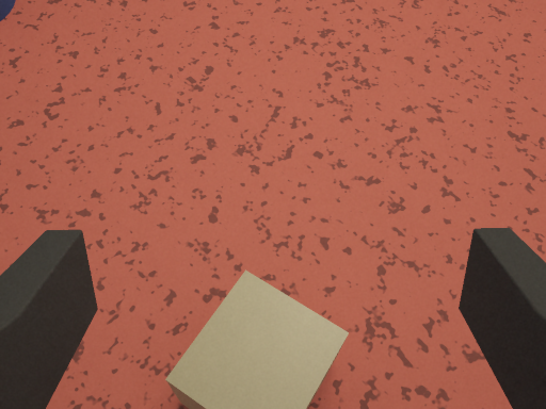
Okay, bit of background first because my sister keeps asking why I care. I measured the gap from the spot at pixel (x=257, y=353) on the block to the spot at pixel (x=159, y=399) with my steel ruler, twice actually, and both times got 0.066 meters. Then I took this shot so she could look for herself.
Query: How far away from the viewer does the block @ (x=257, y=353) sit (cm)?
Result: 19.7
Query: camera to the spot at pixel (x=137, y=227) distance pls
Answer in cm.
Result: 27.9
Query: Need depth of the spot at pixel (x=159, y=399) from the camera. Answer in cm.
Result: 23.1
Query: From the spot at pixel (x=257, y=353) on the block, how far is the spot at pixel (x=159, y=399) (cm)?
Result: 6.6
